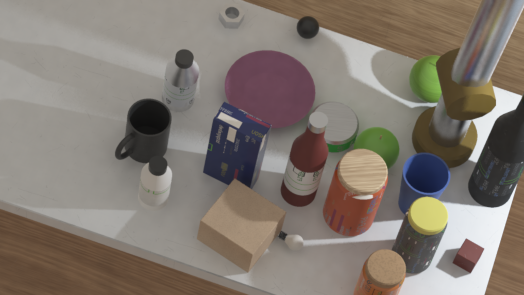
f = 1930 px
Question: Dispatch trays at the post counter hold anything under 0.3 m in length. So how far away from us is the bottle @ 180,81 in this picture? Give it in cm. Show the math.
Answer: Real span ≈ 5.5 cm
Endpoints: (164, 77), (196, 83)
Span in pixels = √((196 − 164)² + (83 − 77)²) = 33 px
Distance from the camera = focal length × real span ÷ span in pixels = 1930 × 5.5 ÷ 33 = 321.7 cm
